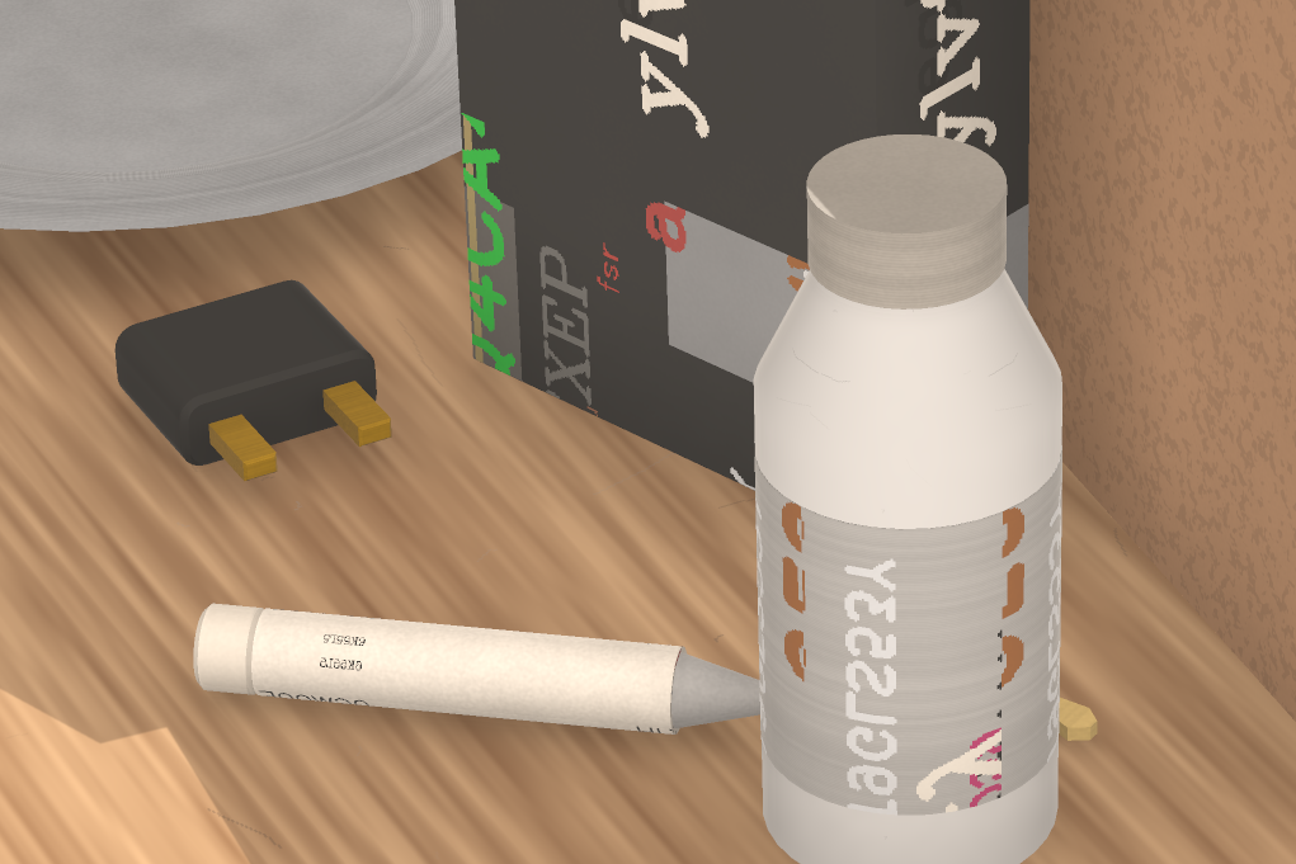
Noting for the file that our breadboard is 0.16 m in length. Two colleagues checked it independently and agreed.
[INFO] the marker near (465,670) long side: 0.094 m
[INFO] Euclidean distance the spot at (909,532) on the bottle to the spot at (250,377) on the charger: 0.183 m
